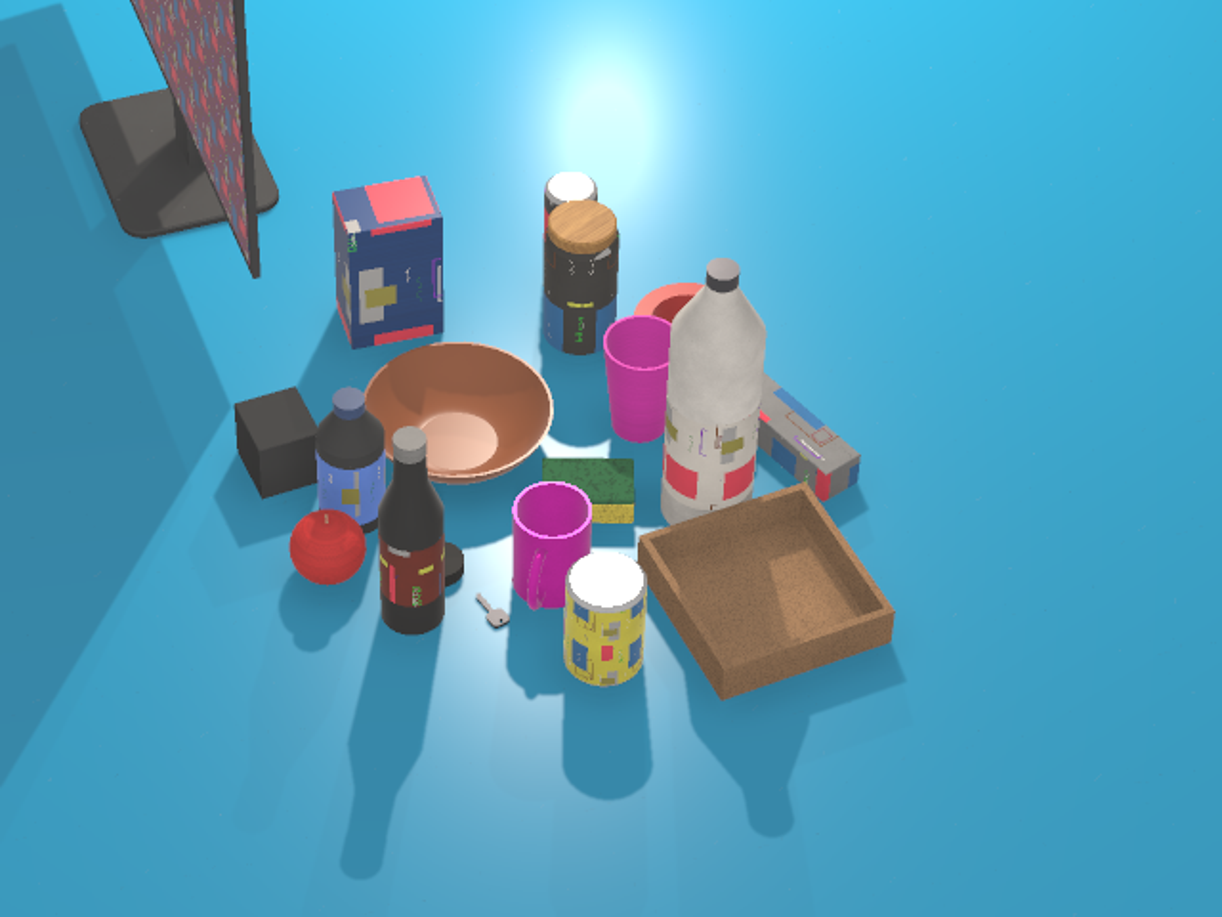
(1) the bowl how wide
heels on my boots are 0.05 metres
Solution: About 0.18 metres.
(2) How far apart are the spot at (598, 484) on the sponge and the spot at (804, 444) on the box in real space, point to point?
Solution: About 0.21 metres.
